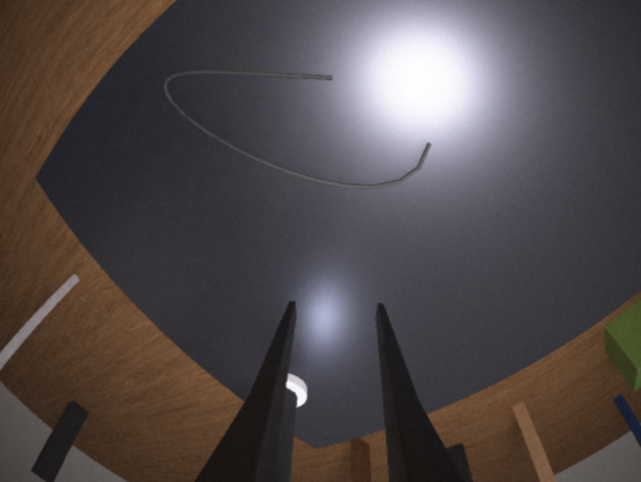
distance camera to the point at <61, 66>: 88.9 cm
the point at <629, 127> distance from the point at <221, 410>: 213.3 cm
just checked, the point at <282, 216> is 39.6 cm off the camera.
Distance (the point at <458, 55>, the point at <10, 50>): 175.5 cm
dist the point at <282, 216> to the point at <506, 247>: 29.8 cm
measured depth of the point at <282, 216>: 39.6 cm
